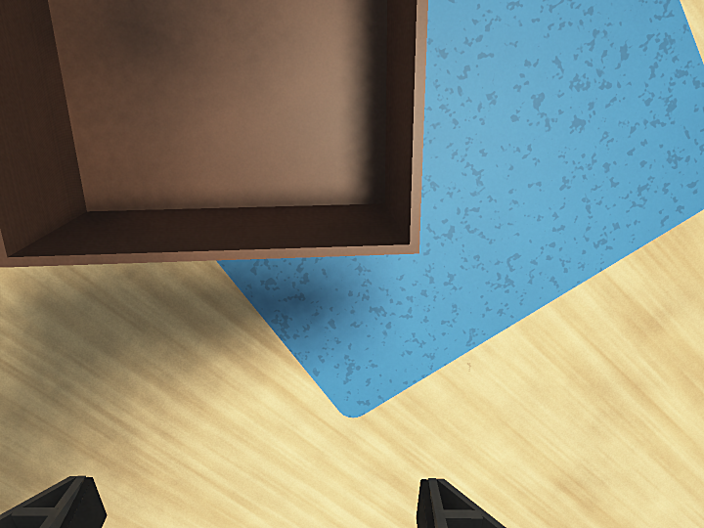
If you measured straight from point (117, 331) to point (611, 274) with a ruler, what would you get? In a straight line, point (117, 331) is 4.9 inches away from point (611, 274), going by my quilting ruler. The segment joining point (117, 331) and point (611, 274) has a length of 4.9 inches.
